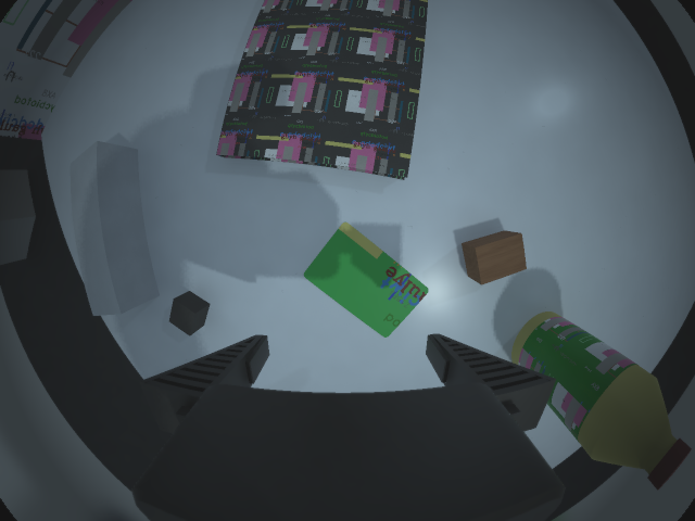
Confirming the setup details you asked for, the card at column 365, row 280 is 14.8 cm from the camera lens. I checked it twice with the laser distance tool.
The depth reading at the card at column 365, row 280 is 14.8 cm.
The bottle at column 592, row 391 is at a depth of 7.3 cm.
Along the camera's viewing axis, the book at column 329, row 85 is 12 cm out.
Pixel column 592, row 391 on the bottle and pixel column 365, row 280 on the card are 13.8 cm apart.
